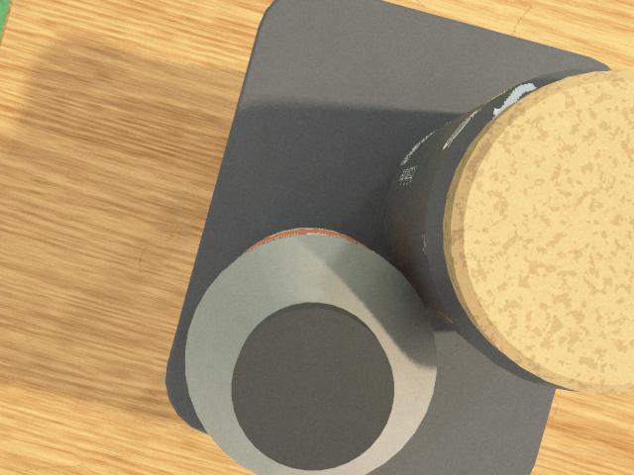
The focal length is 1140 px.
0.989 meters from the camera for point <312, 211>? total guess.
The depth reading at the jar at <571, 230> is 0.198 meters.
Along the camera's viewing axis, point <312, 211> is 0.332 meters out.
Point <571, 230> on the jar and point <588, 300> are 0.013 meters apart.
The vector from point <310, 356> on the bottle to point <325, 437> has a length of 0.015 meters.
